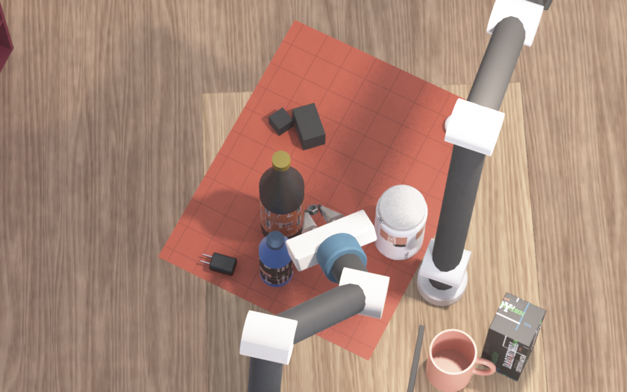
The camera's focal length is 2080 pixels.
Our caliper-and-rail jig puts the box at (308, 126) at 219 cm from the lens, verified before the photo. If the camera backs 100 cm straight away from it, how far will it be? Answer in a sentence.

It works out to 319 cm.

